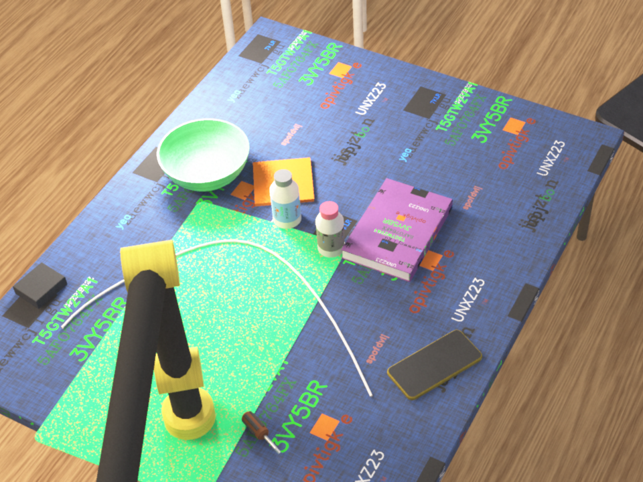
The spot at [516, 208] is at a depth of 6.6 feet.
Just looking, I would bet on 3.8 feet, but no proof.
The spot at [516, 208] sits 6.6 feet from the camera.
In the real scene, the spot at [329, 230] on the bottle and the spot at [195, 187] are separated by 0.9 feet, point to point.
